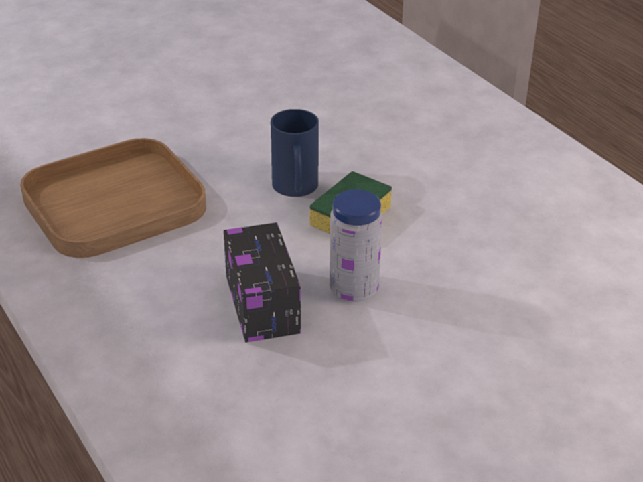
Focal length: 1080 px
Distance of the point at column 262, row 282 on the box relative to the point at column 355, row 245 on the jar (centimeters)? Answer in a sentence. Going straight from the point at column 355, row 245 on the jar to the point at column 262, row 282 on the box covers 12 centimeters.
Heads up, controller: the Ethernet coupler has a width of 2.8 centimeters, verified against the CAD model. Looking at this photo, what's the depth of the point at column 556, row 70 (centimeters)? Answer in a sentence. The point at column 556, row 70 has a depth from the camera of 337 centimeters.
